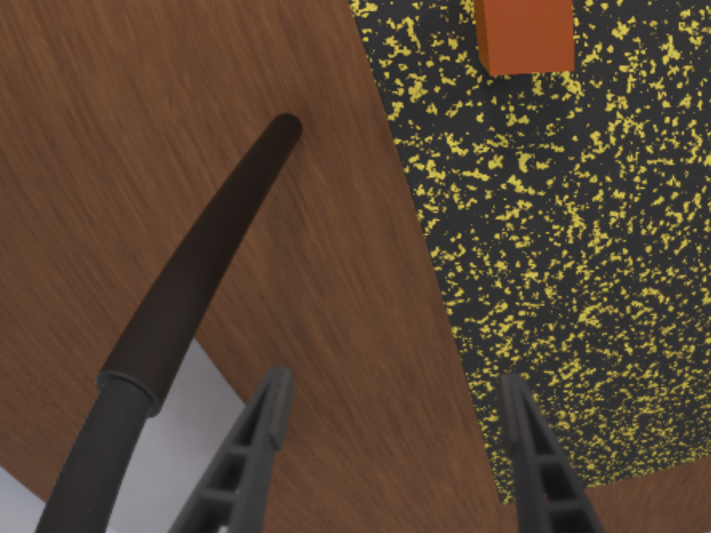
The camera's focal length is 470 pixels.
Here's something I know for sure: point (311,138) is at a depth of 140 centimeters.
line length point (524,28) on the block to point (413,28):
8.8 centimeters.
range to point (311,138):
140 centimeters.
